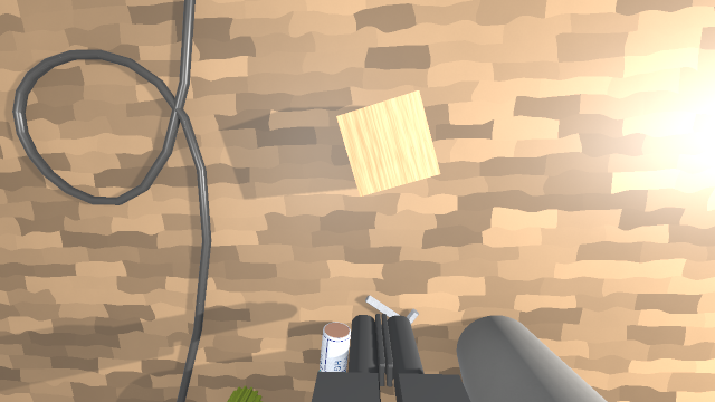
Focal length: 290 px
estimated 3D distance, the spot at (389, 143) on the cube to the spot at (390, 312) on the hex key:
114 mm
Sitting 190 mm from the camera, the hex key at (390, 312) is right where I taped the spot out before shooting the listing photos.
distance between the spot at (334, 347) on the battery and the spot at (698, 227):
227 mm
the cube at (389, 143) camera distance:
139 mm
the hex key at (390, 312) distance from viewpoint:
190 mm
